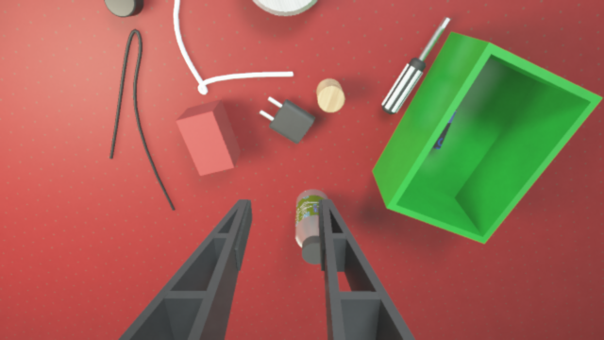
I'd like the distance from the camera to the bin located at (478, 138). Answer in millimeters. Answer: Along the camera's viewing axis, the bin located at (478, 138) is 438 mm out.
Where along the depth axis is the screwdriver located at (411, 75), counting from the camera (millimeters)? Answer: The screwdriver located at (411, 75) sits 388 mm from the camera.
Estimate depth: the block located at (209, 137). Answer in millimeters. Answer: The z-distance from the camera to the block located at (209, 137) is 390 mm.
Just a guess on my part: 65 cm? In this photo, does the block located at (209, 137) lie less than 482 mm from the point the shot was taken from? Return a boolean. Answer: true
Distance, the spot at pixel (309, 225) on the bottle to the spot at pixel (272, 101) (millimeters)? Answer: Measured in 3D, the distance from the spot at pixel (309, 225) on the bottle to the spot at pixel (272, 101) is 148 mm.
